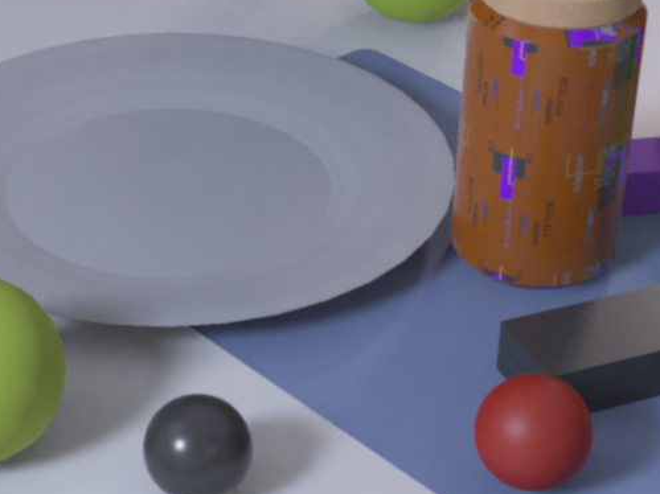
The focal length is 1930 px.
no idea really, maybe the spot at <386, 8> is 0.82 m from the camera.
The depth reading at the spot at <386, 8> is 1.01 m.
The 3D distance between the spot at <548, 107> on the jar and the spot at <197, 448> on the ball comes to 0.2 m.
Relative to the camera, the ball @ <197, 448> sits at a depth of 0.68 m.
